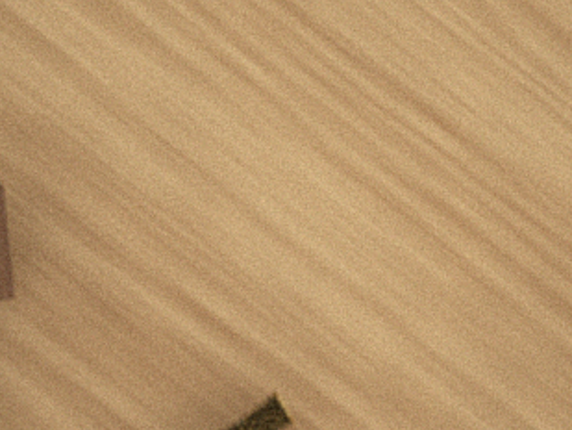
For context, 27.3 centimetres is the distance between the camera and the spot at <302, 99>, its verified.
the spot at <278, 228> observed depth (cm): 25.4
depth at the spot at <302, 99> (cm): 27.3
